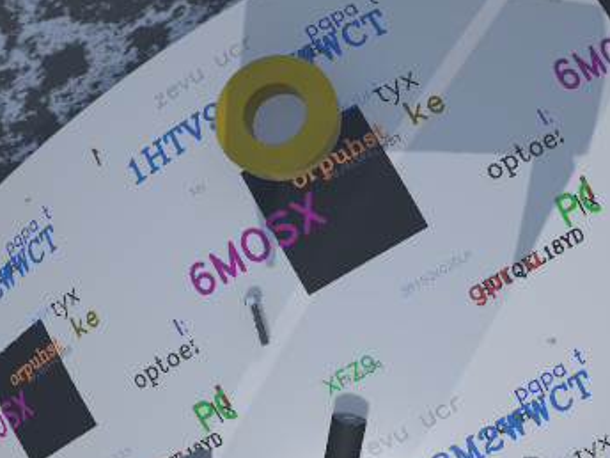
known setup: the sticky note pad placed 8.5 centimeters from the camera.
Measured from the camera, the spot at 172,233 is 27.8 centimeters away.
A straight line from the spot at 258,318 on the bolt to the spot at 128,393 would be 9.5 centimeters long.
